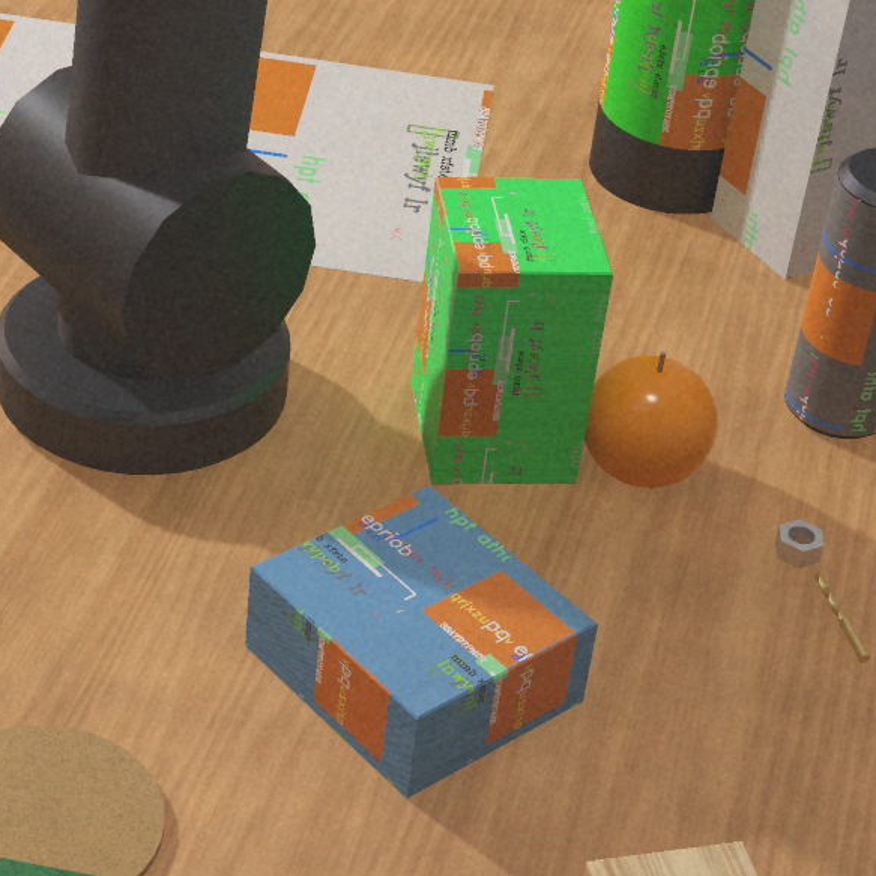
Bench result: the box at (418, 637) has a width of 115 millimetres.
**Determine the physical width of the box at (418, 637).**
115 millimetres

